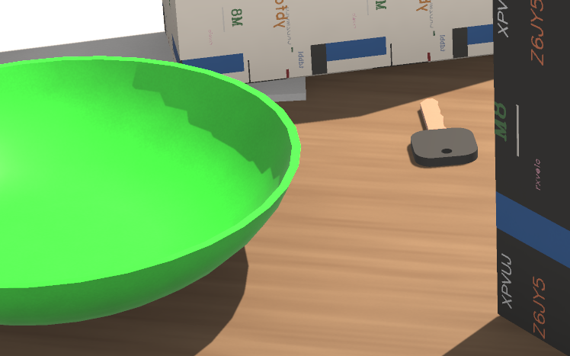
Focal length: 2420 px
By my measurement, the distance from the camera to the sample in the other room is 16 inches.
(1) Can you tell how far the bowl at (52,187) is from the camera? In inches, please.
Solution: 34
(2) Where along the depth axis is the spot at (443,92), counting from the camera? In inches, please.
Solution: 36.4
